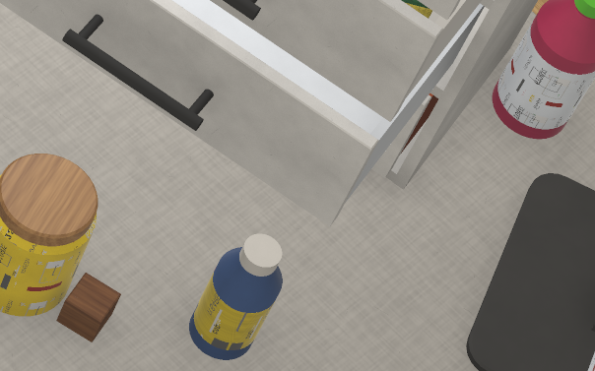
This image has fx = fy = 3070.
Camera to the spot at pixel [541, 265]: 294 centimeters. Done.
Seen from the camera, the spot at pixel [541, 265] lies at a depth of 294 centimeters.
